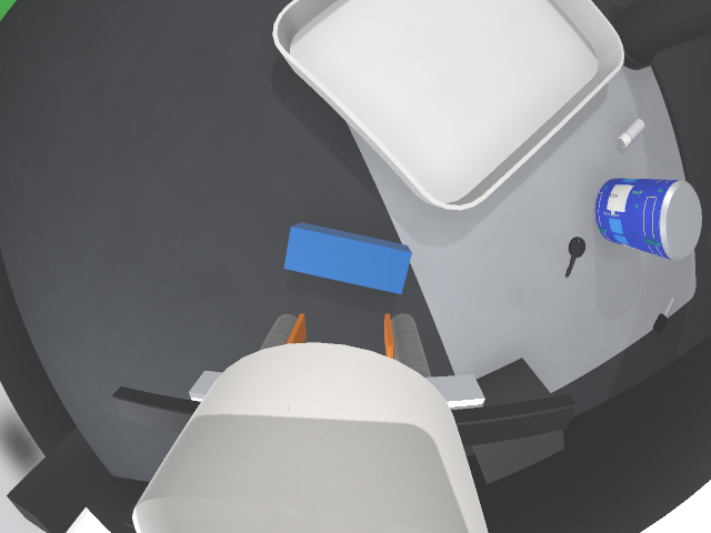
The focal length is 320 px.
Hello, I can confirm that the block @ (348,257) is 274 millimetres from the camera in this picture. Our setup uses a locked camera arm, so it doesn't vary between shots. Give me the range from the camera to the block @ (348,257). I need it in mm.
That's 274 millimetres.
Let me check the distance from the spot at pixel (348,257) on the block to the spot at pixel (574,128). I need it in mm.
It comes to 279 millimetres.
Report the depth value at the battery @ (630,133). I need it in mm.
The camera is 248 millimetres from the battery @ (630,133).
